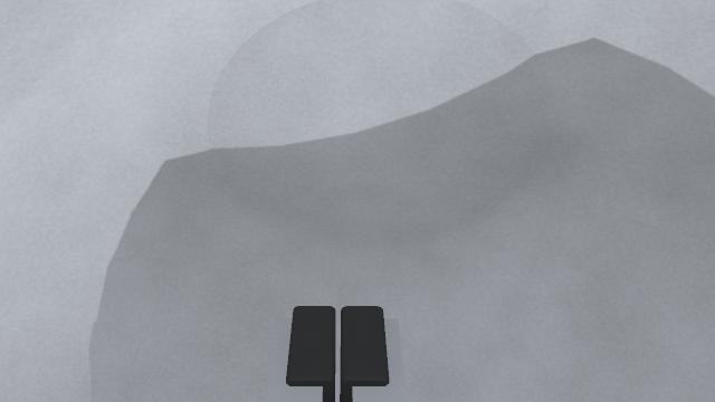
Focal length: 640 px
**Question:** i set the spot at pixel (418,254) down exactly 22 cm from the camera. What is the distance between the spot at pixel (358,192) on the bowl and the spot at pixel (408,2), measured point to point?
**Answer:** 6.7 cm

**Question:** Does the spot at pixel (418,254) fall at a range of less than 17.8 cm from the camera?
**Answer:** No.

